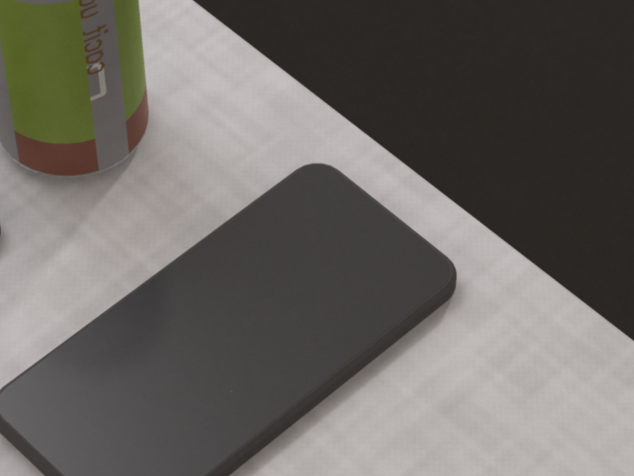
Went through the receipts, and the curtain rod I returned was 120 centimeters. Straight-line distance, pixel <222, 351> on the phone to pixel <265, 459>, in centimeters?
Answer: 3.9 centimeters.
